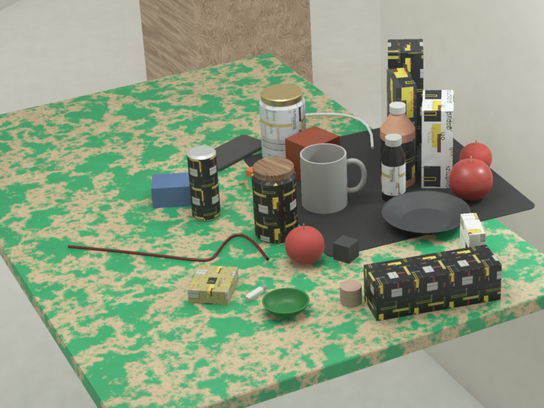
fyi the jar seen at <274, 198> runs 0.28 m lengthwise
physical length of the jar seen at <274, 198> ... 0.28 m
